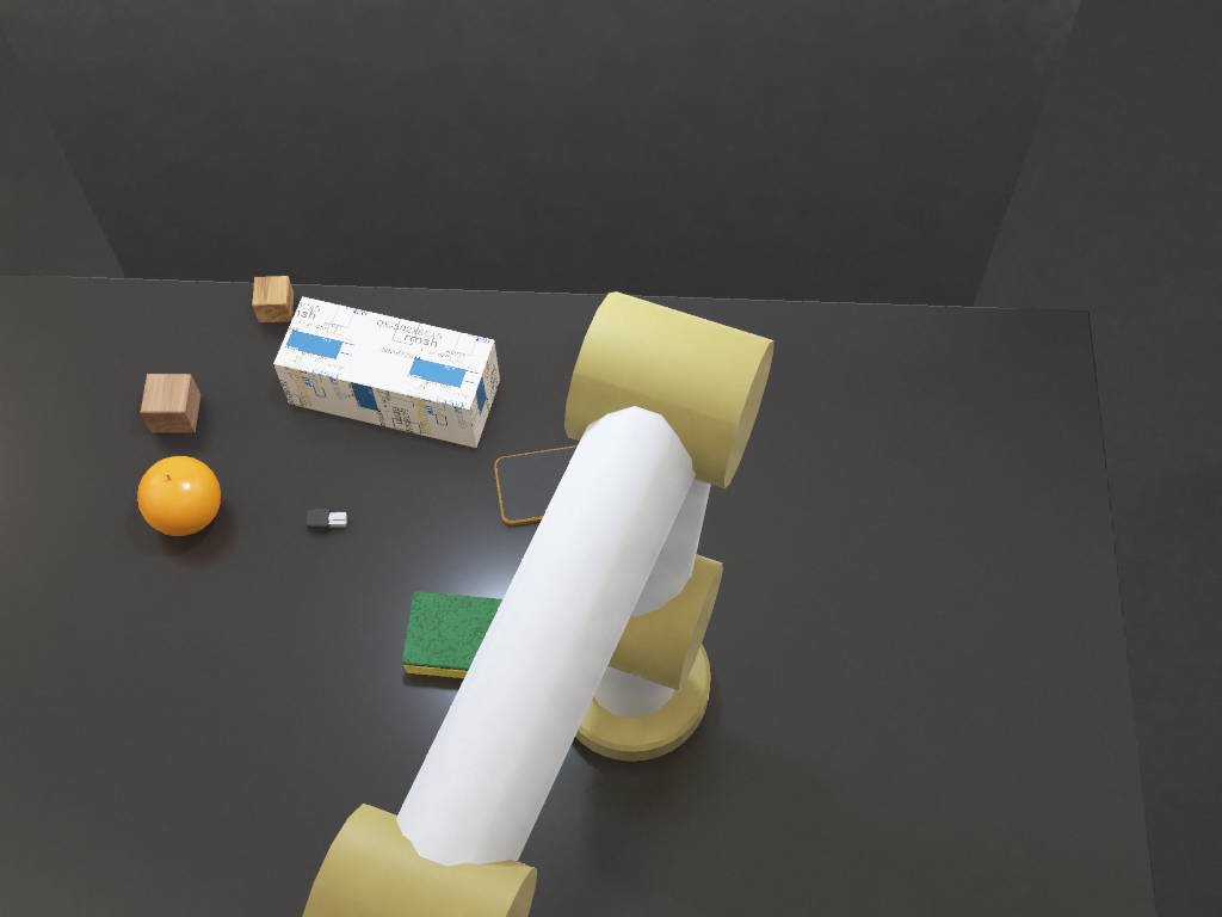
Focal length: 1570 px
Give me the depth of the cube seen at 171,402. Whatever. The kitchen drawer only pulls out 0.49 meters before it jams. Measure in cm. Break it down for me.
Real size ≈ 5.1 cm
Endpoints: (142, 403), (198, 403)
Size in the image = 198 − 142 = 56 px
Distance from the camera = focal length × real size ÷ size in the image = 1570 × 5.1 ÷ 56 = 143.0 cm
